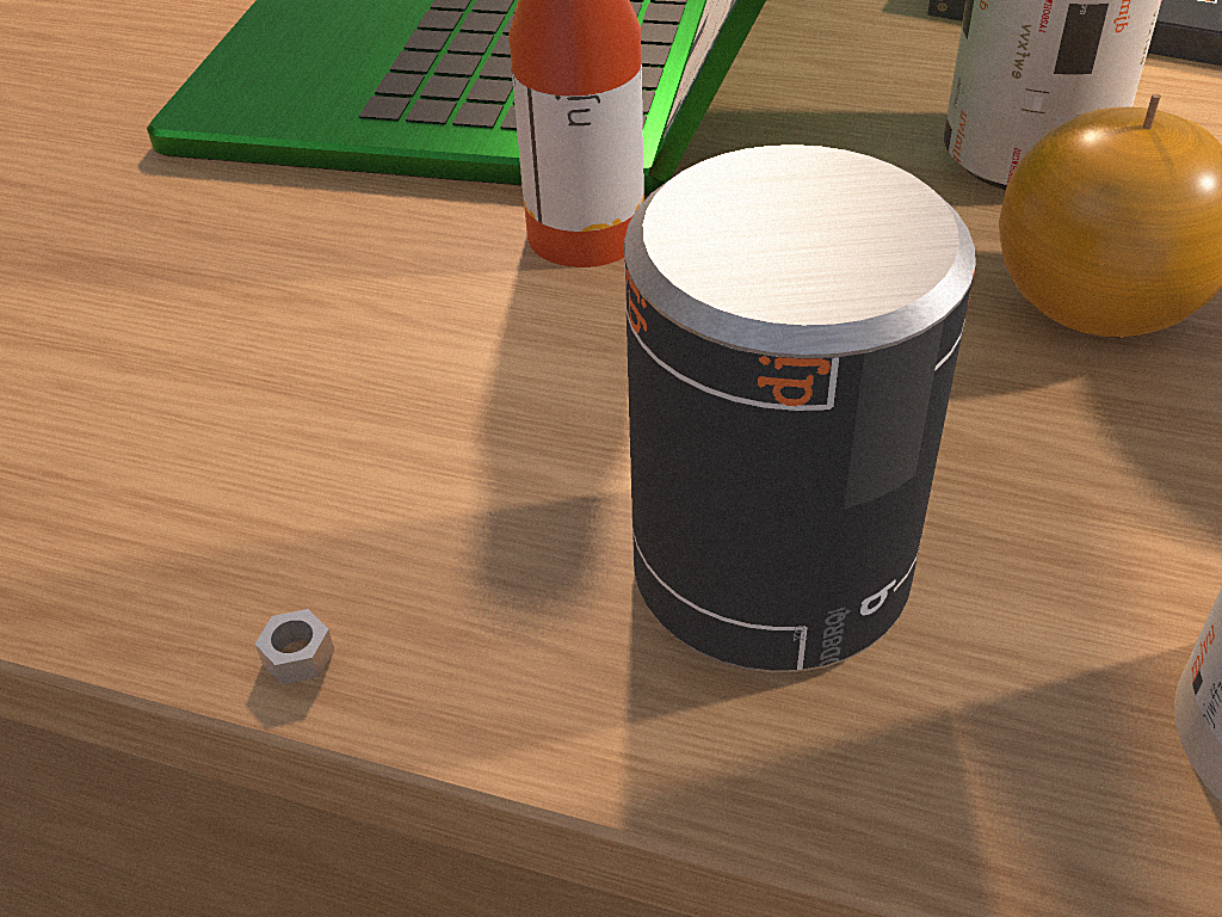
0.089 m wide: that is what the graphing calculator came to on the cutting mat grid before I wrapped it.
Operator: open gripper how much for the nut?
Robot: around 0.018 m
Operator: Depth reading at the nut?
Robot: around 0.336 m
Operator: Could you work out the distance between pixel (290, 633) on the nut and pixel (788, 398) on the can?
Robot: around 0.152 m
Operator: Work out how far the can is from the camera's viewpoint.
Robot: around 0.259 m
